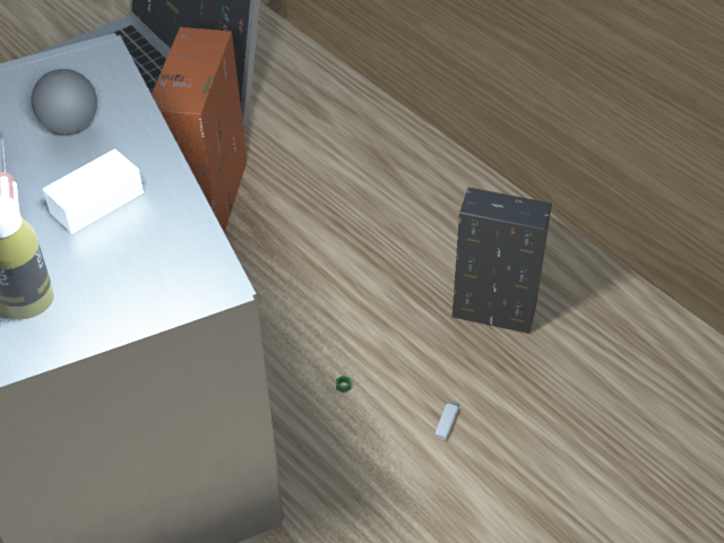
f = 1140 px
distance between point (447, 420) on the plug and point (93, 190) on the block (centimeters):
47.6
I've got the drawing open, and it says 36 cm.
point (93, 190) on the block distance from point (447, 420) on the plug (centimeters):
36
